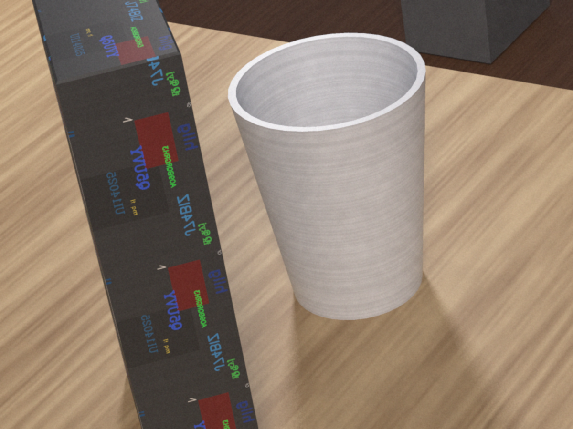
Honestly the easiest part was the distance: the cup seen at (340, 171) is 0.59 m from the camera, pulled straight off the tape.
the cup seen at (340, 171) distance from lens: 0.59 m
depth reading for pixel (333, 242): 0.611 m
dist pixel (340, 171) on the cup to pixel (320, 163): 0.008 m
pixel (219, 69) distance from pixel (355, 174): 0.236 m
